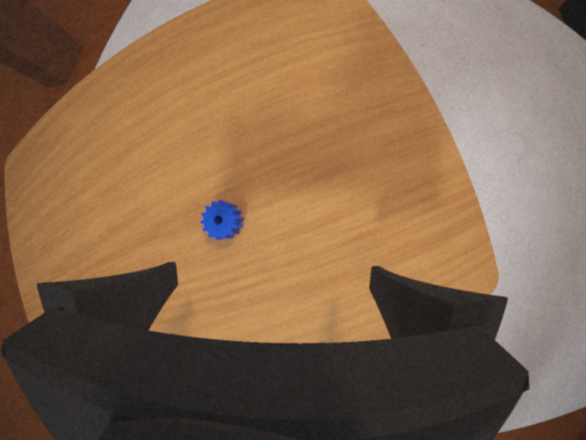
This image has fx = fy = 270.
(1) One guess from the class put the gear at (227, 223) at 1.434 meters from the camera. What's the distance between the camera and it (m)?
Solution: ~0.194 meters
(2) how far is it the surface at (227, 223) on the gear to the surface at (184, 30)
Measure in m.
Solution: ~0.228 meters
